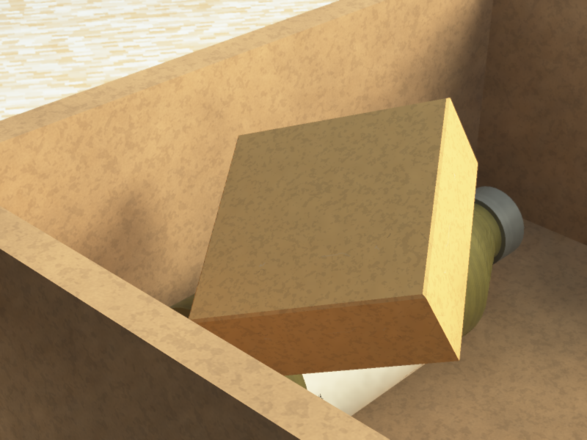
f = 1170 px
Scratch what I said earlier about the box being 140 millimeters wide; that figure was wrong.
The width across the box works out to 78 millimeters.
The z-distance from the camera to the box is 322 millimeters.
